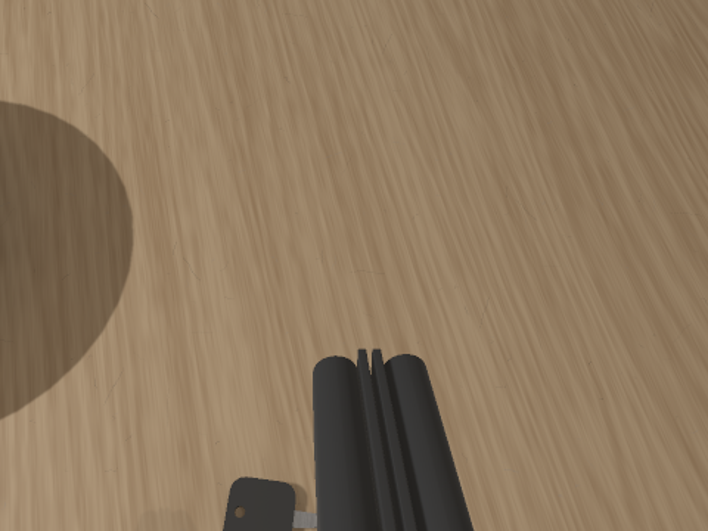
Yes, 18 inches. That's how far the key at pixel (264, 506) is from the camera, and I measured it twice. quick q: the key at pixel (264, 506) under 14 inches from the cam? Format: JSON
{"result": false}
